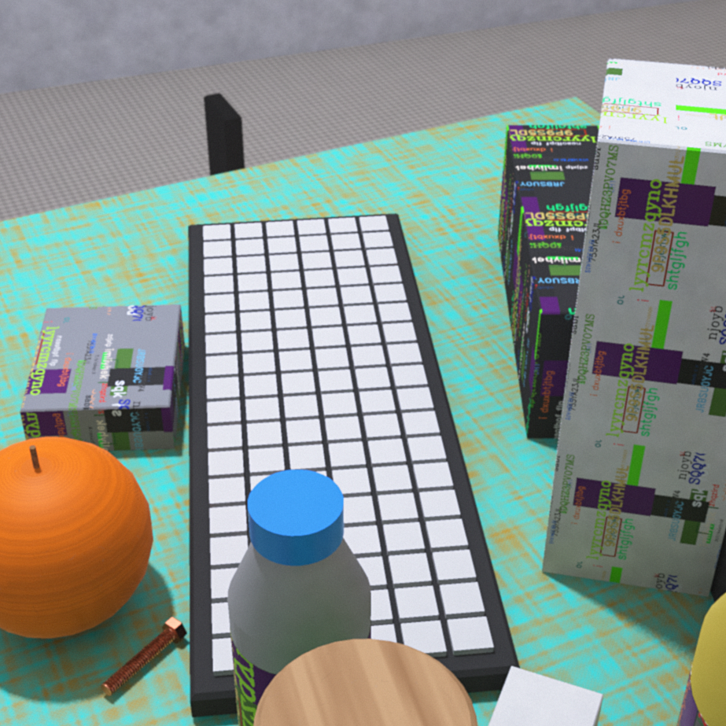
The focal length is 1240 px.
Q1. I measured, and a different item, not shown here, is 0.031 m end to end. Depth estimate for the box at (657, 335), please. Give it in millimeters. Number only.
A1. 463

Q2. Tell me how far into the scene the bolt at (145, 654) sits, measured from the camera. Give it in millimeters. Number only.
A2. 502

